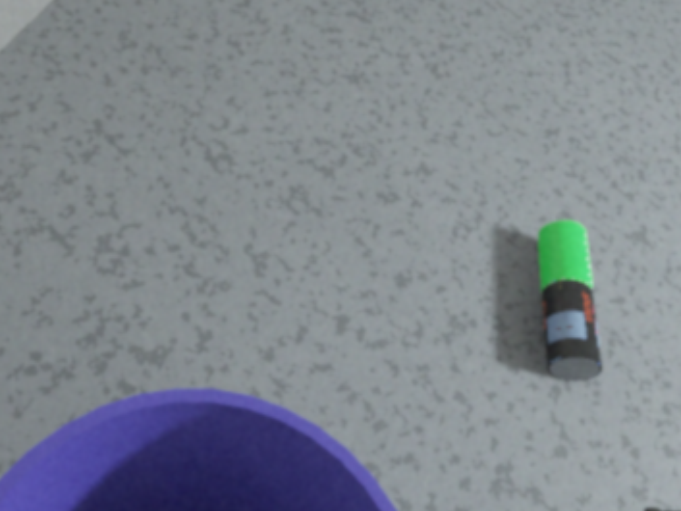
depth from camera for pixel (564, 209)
I'd say 37.2cm.
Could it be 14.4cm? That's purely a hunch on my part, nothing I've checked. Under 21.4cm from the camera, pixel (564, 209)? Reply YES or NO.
NO
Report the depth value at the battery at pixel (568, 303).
31.2cm.
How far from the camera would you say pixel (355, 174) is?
About 34.7cm.
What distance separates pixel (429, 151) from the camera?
The depth is 37cm.
